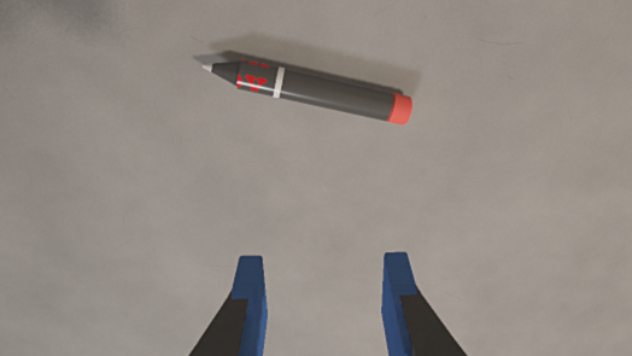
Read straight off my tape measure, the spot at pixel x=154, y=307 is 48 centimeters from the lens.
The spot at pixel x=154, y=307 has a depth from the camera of 48 centimeters.
